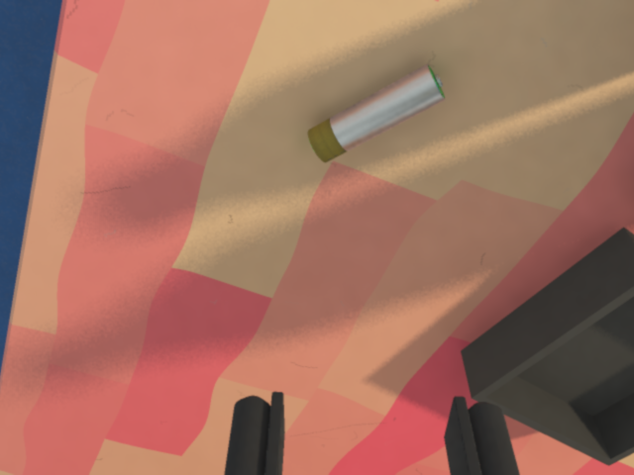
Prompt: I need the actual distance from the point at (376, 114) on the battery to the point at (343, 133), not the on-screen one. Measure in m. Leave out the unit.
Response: 0.014

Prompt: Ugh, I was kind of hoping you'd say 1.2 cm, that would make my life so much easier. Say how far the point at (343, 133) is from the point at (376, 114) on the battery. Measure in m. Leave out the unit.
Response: 0.014

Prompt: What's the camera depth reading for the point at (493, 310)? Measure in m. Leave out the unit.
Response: 0.298

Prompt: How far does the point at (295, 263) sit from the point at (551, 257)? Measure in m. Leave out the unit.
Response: 0.116

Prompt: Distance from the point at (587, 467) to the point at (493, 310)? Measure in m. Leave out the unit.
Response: 0.163

